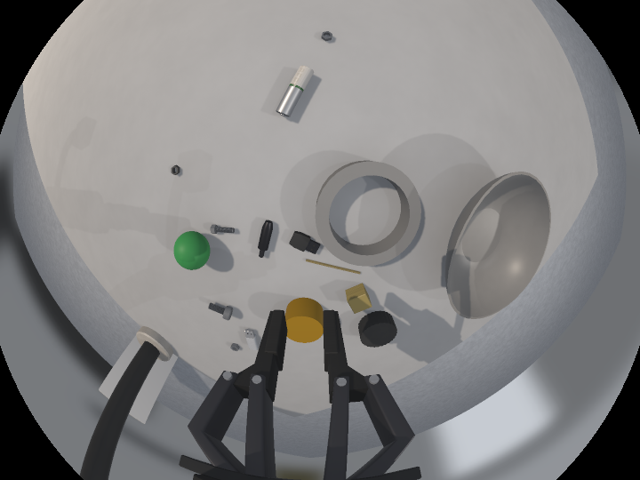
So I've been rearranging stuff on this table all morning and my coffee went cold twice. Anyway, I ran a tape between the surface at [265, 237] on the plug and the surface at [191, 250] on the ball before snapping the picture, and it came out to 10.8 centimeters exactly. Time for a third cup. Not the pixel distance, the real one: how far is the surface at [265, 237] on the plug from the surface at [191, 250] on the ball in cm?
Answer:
10.8 centimeters
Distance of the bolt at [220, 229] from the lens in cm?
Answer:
28.5 centimeters
